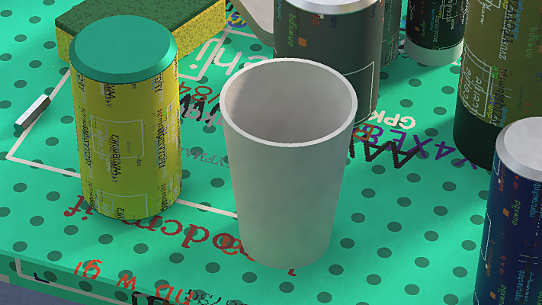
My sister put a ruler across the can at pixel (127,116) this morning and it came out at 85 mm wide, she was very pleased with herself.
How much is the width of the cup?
92 mm wide.
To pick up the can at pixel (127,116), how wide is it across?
85 mm wide.
